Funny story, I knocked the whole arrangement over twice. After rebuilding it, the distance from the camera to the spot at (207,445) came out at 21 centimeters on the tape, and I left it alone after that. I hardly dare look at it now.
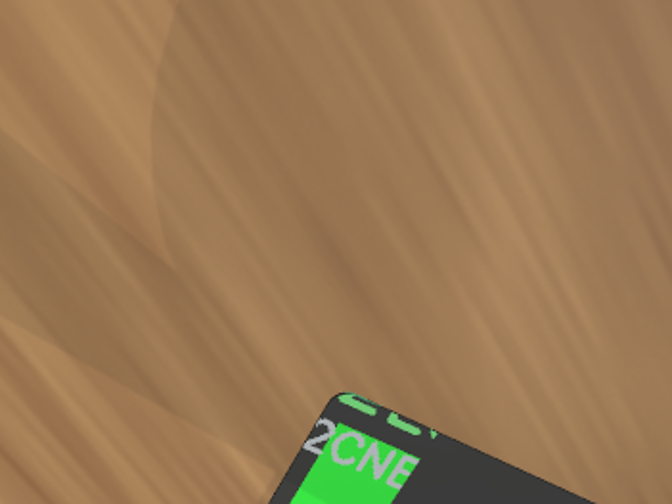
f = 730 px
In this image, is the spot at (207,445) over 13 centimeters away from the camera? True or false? true
